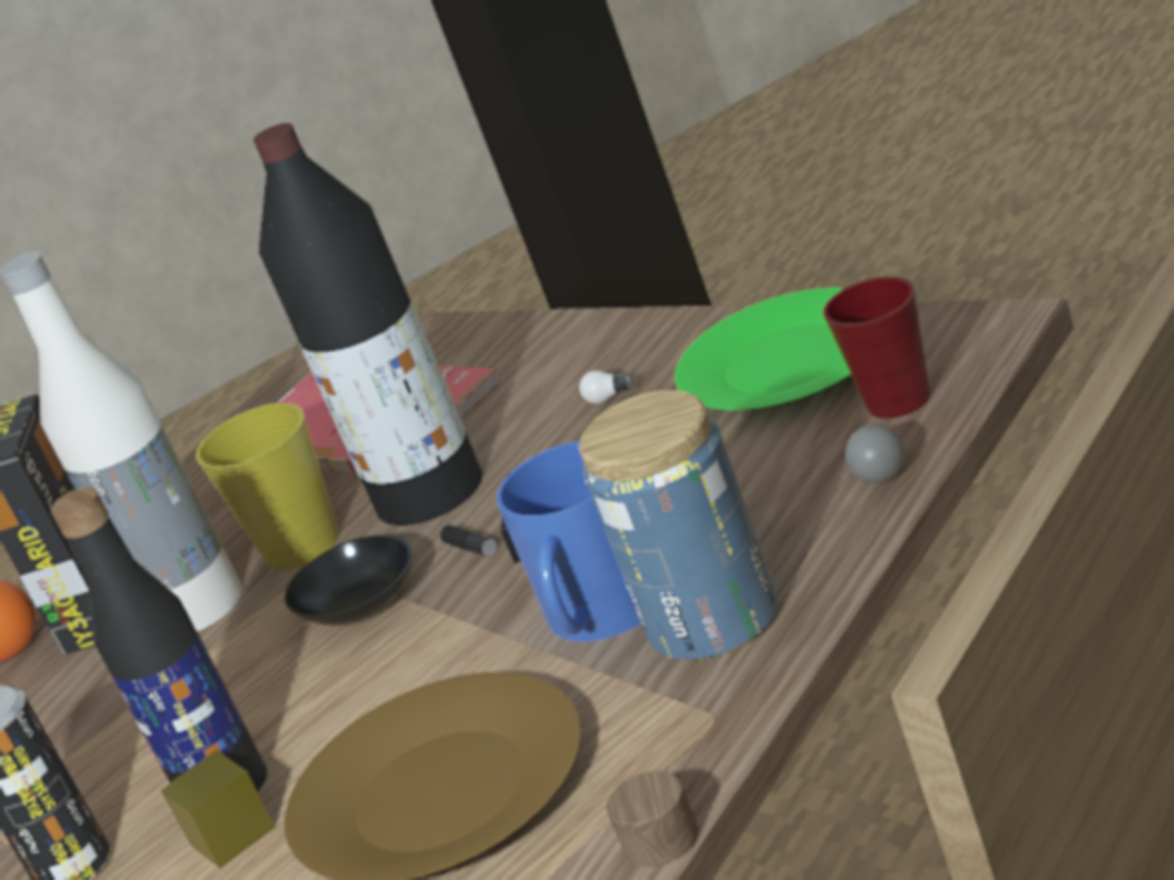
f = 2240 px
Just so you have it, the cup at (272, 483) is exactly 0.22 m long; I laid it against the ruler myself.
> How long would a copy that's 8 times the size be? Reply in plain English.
That comes to 1.76 m.
